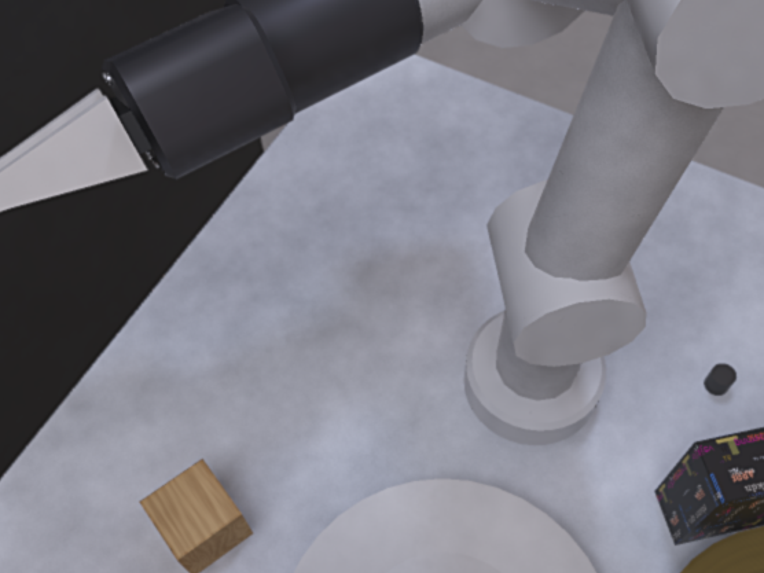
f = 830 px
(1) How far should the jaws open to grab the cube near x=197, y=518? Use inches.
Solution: Maybe 1.8 inches.
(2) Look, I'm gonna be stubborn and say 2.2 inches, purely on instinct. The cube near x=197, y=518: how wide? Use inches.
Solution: About 1.8 inches across.
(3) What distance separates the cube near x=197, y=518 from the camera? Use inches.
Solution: Depth: 20.1 inches.
